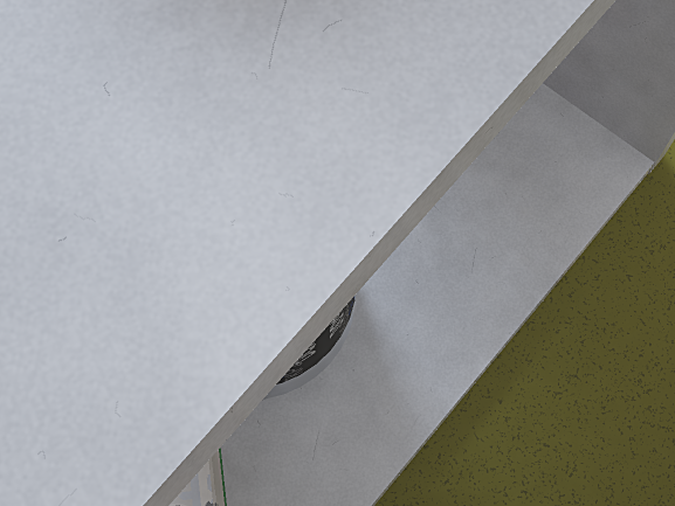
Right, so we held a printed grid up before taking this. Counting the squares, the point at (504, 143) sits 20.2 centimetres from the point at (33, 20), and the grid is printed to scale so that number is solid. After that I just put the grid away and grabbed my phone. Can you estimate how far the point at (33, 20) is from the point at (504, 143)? 20.2 centimetres
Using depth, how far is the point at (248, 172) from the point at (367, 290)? about 18.3 centimetres
